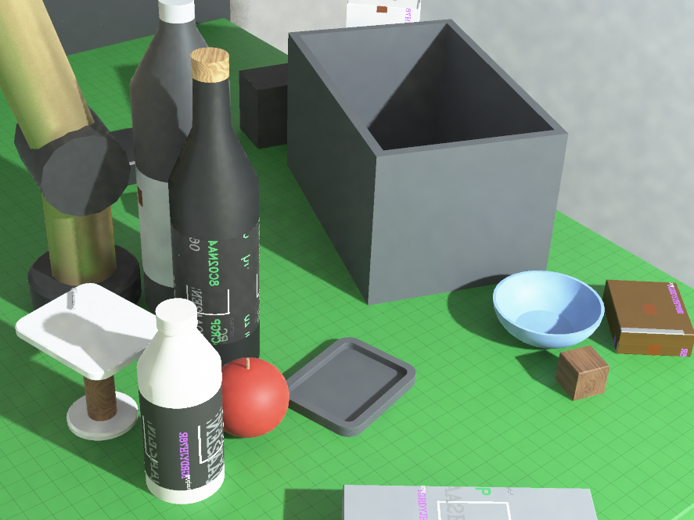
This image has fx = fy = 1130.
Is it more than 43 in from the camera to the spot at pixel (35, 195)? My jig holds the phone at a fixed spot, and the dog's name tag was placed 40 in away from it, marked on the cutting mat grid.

Yes

